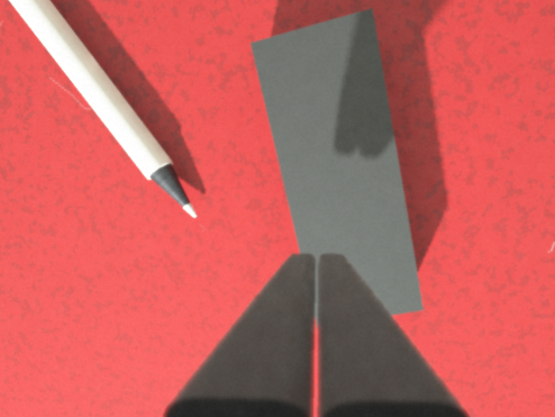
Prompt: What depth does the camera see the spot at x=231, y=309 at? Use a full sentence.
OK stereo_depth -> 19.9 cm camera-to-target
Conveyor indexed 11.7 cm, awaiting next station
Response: In camera coordinates, the spot at x=231, y=309 has a depth of 19.9 cm.

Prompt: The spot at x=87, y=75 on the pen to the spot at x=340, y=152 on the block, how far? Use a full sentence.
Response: As the crow flies, the spot at x=87, y=75 on the pen to the spot at x=340, y=152 on the block is 12.8 cm.

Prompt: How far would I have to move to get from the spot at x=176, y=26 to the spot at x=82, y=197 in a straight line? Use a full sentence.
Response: In the real scene, the spot at x=176, y=26 and the spot at x=82, y=197 are separated by 10.6 cm, point to point.

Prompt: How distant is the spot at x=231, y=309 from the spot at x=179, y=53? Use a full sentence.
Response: Between the spot at x=179, y=53 and the spot at x=231, y=309, the distance is 14 cm.

